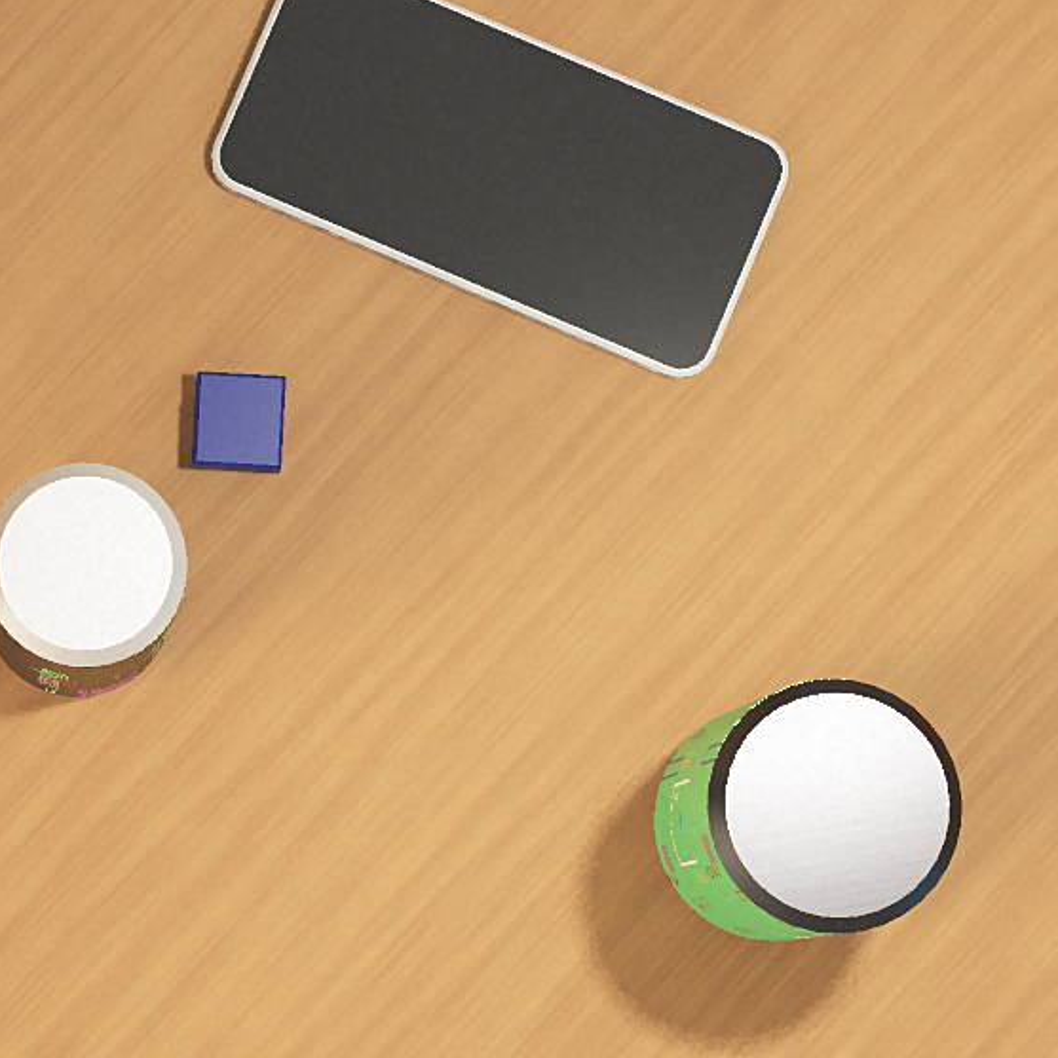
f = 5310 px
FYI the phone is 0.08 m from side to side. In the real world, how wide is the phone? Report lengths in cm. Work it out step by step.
Physical size = 8.0 cm (from the question)
There's nothing to calculate: the width is 8.0 cm.
